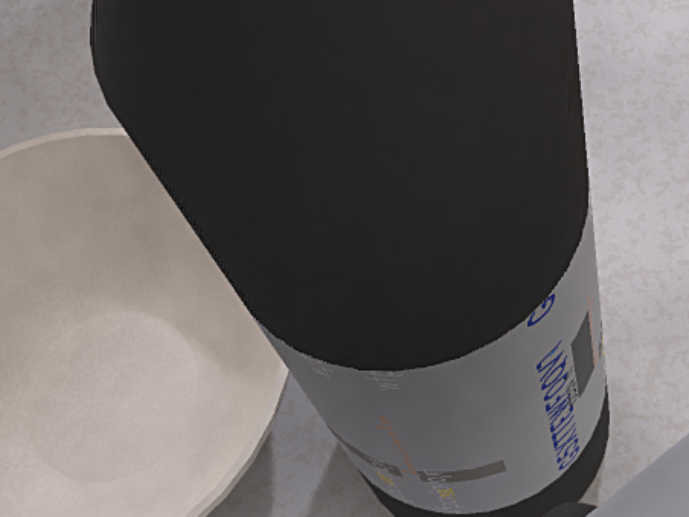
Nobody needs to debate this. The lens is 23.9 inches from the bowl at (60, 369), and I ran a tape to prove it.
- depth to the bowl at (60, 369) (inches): 23.9
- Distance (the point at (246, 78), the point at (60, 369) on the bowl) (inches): 15.1
